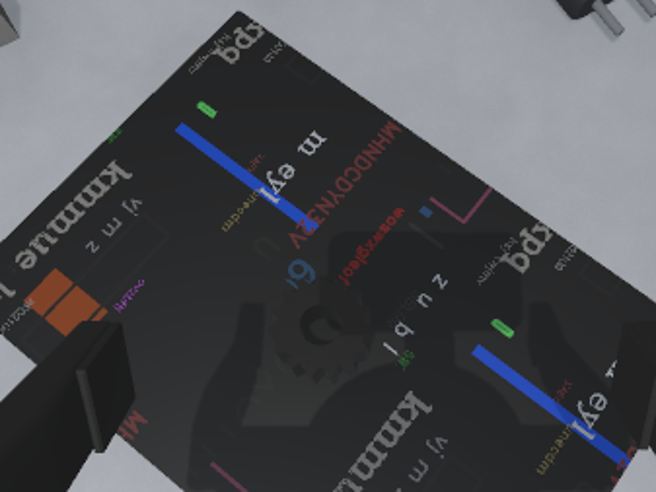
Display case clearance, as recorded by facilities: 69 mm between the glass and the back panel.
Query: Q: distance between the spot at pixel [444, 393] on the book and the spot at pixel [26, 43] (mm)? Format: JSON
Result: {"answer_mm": 228}
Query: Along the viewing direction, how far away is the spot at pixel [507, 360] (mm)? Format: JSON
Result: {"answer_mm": 212}
